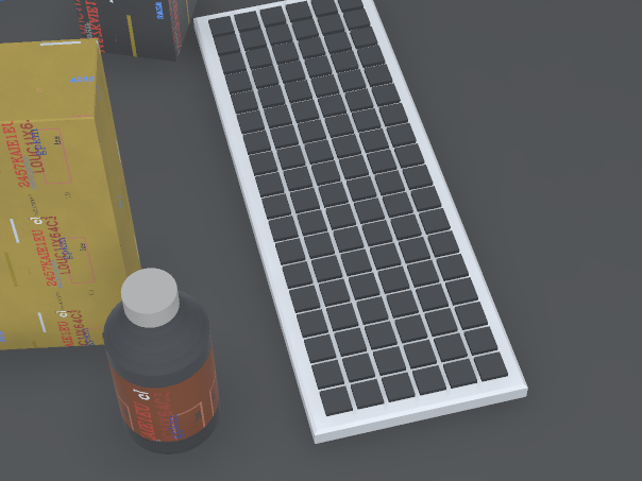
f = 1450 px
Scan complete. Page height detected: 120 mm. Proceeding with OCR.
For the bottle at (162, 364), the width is 57 mm.
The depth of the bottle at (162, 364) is 781 mm.
